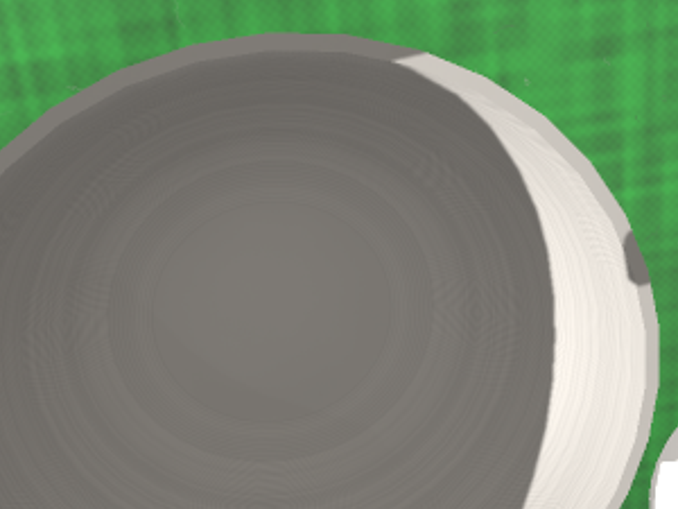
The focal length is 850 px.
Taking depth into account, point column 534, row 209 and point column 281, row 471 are 10.1 cm apart.
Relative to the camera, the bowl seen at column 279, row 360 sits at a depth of 22.6 cm.
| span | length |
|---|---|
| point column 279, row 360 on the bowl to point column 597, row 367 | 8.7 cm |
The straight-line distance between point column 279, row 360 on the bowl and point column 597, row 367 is 8.7 cm.
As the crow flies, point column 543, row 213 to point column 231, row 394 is 10.3 cm.
